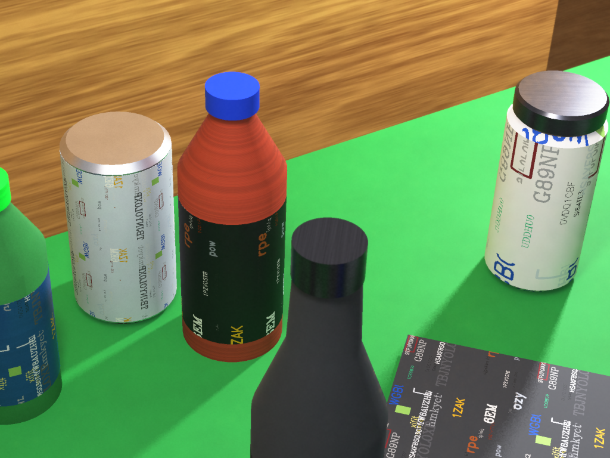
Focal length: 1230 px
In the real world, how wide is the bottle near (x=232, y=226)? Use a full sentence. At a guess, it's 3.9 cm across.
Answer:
In reality, the bottle near (x=232, y=226) is 6.2 cm wide.
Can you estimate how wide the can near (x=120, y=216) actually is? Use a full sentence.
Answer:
The can near (x=120, y=216) measures 6.4 cm across.
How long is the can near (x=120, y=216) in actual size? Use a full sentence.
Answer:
The longest visible dimension of the can near (x=120, y=216) is 13.3 cm.
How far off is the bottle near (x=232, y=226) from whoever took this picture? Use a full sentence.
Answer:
The camera sees the bottle near (x=232, y=226) at a depth of 69.1 cm.
